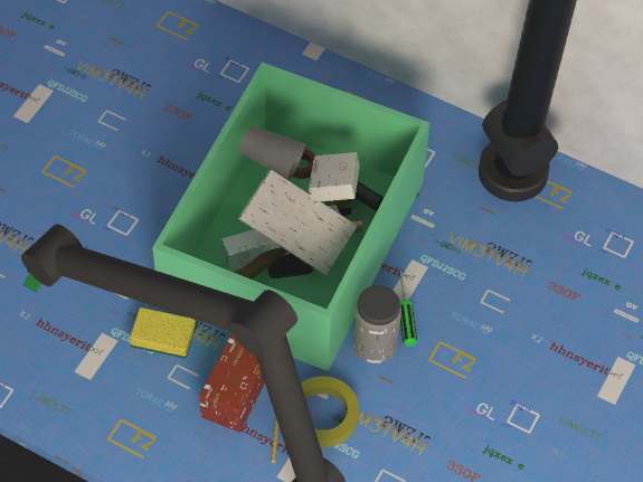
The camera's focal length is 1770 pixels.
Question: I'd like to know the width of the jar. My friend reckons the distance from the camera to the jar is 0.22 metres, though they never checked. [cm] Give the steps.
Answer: Distance from the camera ≈ 271.9 cm
Edges: (355, 322), (398, 326)
Apparent size = √((398 − 355)² + (326 − 322)²) = 43 px
Actual size = distance from the camera × apparent size ÷ focal length = 271.9 × 43 ÷ 1770 = 6.6 cm
